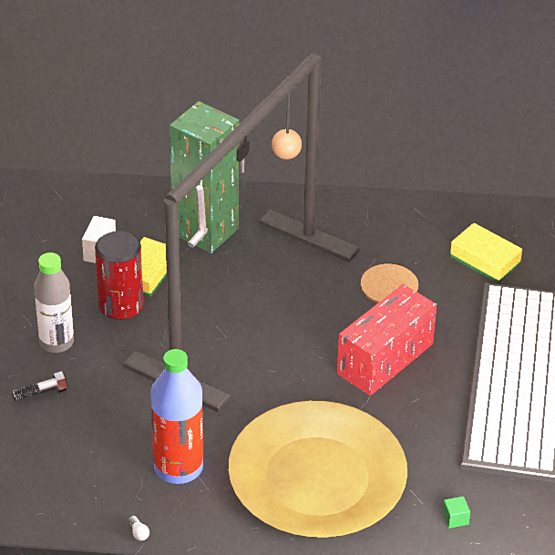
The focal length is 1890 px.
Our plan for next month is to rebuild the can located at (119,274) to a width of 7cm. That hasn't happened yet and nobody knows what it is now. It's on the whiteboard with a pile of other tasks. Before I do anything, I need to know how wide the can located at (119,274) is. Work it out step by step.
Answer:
Distance from the camera ≈ 270.9 cm
Endpoints: (96, 276), (142, 273)
Size in pixels = √((142 - 96)² + (276 - 273)²) = 46 px
Real size = distance from the camera · size in pixels / focal length = 270.9 · 46 / 1890 = 6.6 cm
